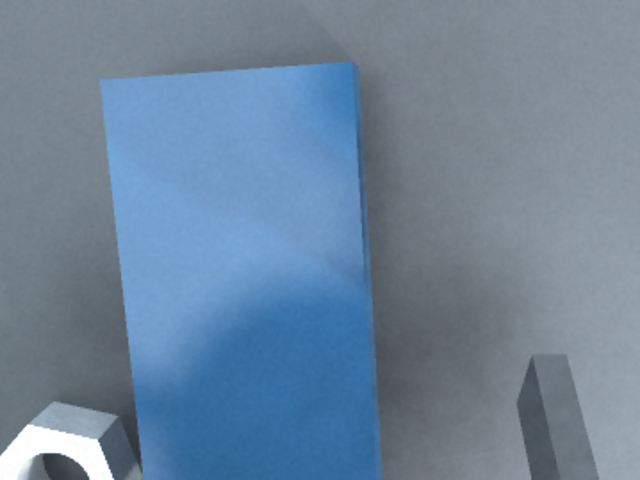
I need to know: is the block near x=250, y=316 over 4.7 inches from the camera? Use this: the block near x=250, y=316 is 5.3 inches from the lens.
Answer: yep
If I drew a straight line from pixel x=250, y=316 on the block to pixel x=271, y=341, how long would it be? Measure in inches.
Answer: 0.2 inches
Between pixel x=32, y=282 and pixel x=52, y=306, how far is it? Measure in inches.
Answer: 0.2 inches
